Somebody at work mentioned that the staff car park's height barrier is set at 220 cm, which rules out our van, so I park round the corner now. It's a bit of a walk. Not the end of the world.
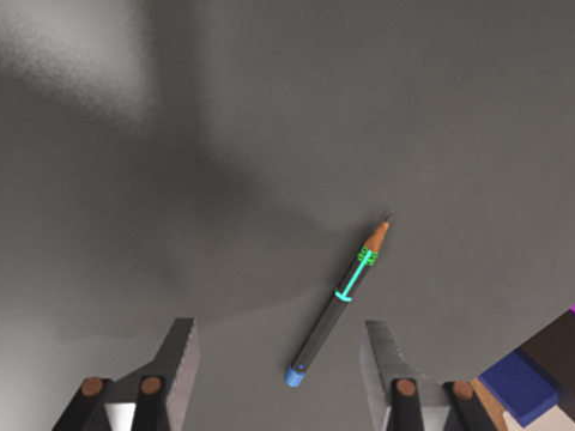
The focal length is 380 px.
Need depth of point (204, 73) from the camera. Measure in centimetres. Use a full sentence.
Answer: The depth of point (204, 73) is 10 cm.
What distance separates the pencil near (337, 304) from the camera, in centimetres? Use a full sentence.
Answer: The pencil near (337, 304) sits 16 cm from the camera.
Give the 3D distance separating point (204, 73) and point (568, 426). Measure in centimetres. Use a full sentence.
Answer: As the crow flies, point (204, 73) to point (568, 426) is 277 cm.
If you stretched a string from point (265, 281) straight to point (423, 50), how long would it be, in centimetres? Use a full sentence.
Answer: The Euclidean distance from point (265, 281) to point (423, 50) measures 10 cm.
